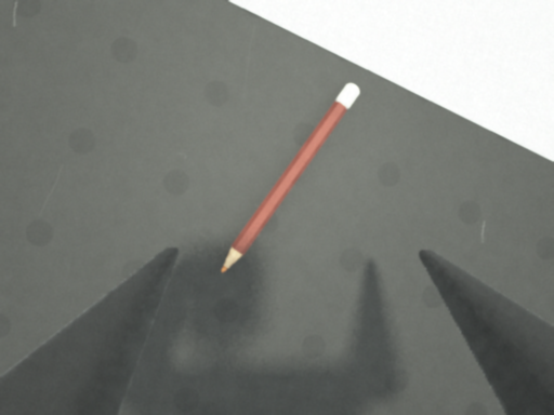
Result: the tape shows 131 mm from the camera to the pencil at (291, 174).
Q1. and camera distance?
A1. 131 mm

